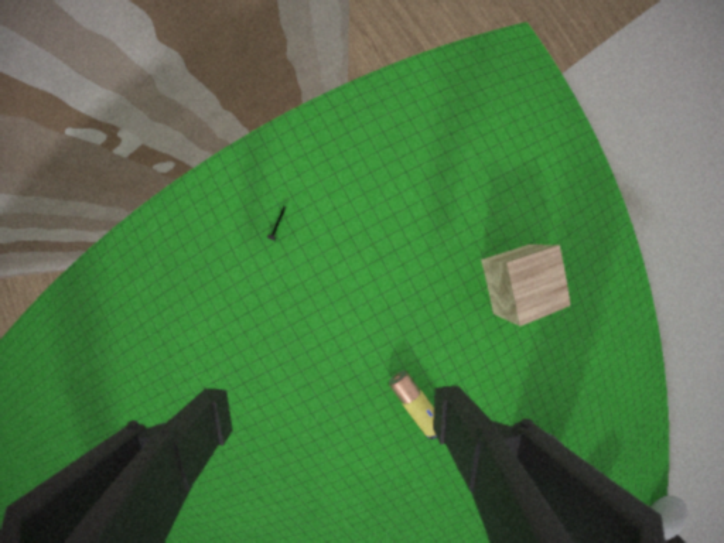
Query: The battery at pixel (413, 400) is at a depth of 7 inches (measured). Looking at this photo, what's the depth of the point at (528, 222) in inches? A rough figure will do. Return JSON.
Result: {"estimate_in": 7}
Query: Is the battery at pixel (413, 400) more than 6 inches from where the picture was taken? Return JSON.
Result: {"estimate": true}
